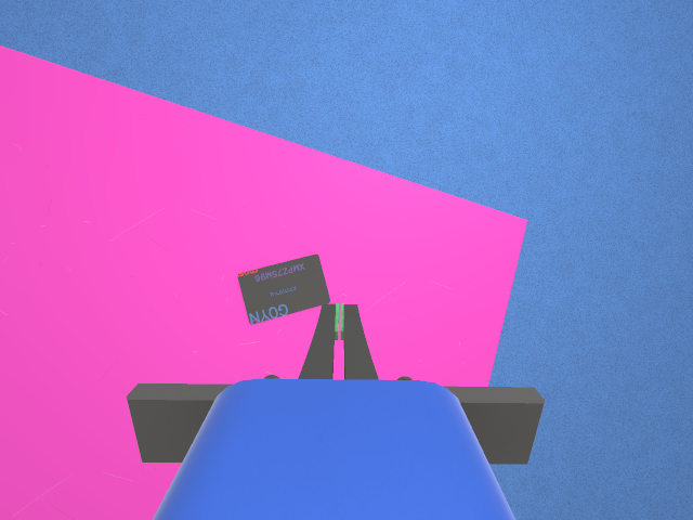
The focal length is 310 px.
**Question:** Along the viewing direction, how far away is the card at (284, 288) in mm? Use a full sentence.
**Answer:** Seen from the camera, the card at (284, 288) lies at a depth of 328 mm.

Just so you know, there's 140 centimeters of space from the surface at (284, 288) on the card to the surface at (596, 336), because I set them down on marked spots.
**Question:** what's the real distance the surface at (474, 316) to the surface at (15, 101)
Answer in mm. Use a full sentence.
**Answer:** The straight-line distance between the surface at (474, 316) and the surface at (15, 101) is 547 mm.

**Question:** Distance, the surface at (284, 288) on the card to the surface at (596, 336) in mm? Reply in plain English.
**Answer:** Straight-line distance, the surface at (284, 288) on the card to the surface at (596, 336): 1400 mm.

